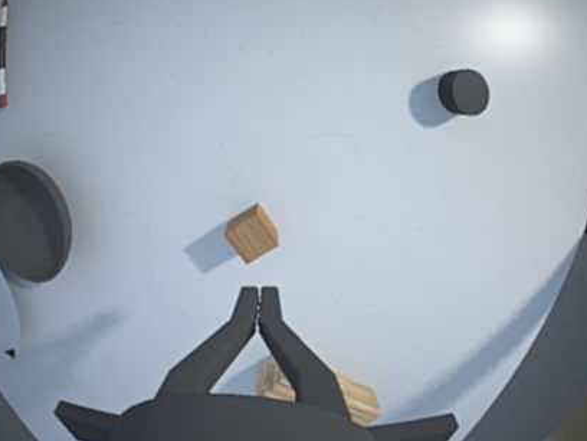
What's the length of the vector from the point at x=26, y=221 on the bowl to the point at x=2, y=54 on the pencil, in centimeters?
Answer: approx. 14.7 centimeters
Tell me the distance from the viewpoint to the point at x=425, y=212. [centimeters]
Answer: approx. 22.3 centimeters
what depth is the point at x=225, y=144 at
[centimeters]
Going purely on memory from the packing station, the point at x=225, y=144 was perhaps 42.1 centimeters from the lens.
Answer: approx. 19.6 centimeters
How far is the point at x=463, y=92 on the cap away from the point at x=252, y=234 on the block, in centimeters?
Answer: approx. 17.1 centimeters
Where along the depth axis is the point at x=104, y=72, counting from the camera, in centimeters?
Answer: approx. 16.8 centimeters
